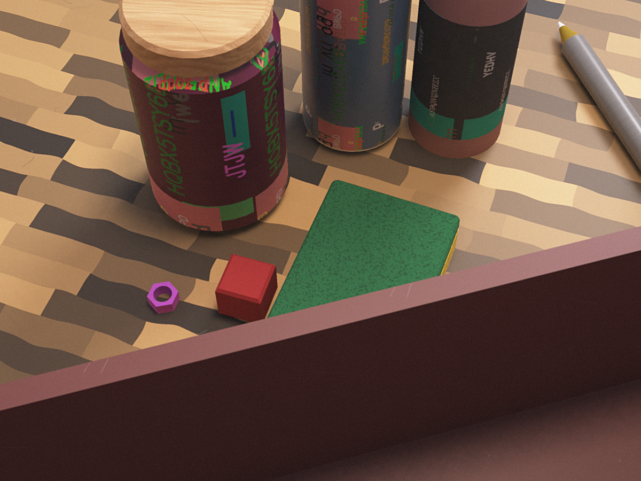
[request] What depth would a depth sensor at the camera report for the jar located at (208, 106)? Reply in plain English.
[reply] Roughly 434 mm.
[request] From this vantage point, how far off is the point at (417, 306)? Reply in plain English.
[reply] Estimated at 352 mm.
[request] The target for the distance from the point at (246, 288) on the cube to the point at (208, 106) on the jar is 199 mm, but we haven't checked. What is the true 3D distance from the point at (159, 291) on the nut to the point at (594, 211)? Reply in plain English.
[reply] About 220 mm.
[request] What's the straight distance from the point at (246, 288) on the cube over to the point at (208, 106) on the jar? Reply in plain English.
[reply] Roughly 88 mm.
